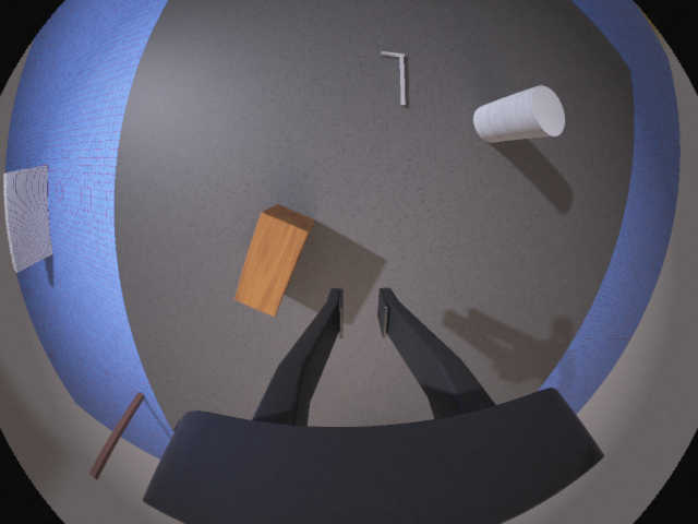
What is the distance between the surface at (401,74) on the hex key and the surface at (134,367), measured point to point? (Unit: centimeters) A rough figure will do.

233 cm

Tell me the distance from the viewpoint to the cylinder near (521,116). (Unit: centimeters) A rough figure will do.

12 cm

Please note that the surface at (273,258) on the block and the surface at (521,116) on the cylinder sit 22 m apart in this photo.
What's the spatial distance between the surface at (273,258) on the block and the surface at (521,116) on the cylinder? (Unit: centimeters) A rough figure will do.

That 22 m doesn't fit this picture. I'd estimate 22 cm.

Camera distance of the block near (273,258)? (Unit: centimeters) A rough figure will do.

17 cm

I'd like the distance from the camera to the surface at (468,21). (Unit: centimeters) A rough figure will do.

14 cm

